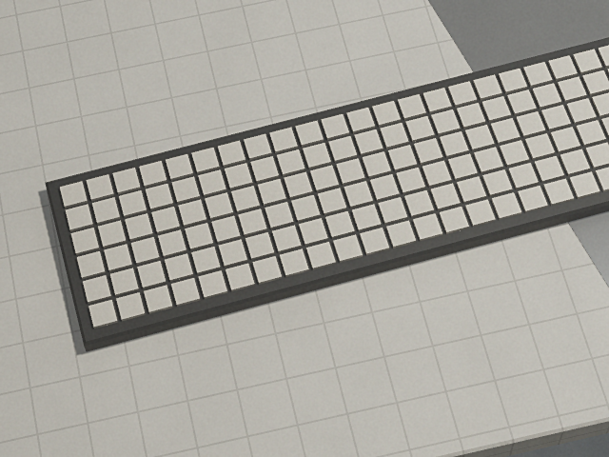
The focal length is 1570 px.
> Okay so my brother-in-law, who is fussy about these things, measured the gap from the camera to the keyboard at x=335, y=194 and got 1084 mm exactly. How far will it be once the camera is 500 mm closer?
584 mm.
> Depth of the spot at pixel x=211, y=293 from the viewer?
About 1052 mm.
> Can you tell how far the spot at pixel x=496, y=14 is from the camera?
About 1170 mm.
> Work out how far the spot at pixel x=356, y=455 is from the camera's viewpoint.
About 1015 mm.
